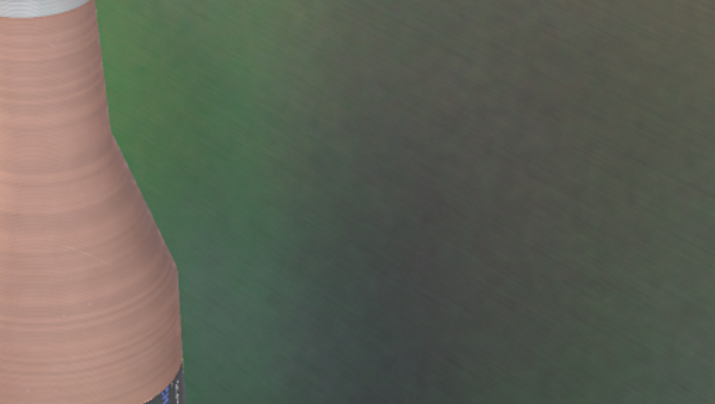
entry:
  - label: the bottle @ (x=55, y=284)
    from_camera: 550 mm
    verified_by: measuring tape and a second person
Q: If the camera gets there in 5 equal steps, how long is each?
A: 110 mm
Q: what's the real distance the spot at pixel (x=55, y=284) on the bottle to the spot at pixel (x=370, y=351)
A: Approx. 84 mm
